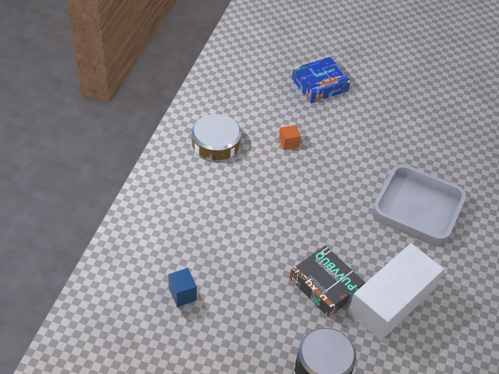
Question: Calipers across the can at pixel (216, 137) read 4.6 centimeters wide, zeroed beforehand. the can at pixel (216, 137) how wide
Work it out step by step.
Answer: Actual size ≈ 4.6 cm (from the question)
So the width is 4.6 cm.
